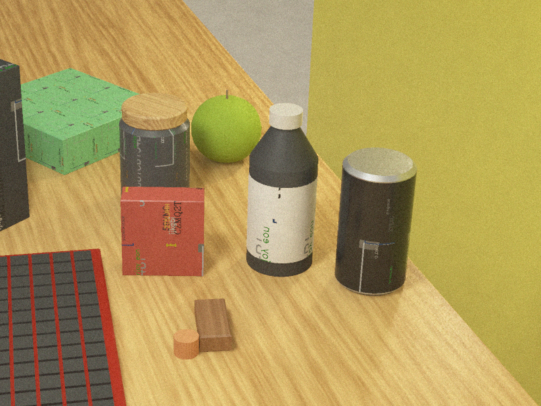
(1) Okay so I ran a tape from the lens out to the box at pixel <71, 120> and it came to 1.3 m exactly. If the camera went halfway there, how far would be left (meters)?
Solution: 0.65 m
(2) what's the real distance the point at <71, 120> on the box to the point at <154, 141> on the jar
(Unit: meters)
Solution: About 0.187 m
